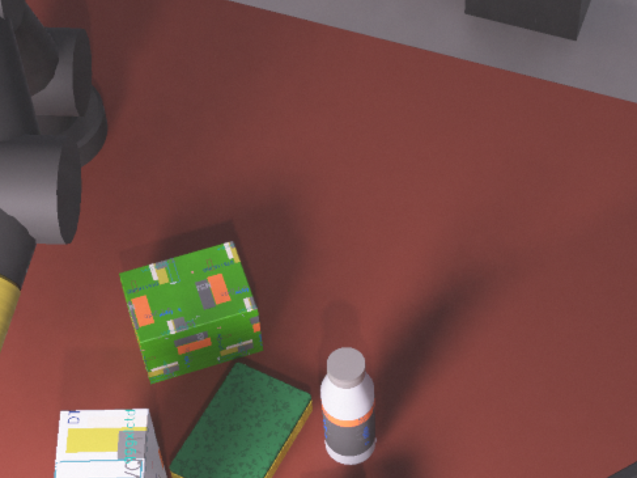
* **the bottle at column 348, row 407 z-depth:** 1.29 m
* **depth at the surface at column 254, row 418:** 1.37 m
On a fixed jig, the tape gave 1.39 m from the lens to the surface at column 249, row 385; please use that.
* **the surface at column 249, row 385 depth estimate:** 1.39 m
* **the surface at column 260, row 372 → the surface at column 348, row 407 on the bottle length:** 0.13 m
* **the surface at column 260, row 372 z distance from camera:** 1.4 m
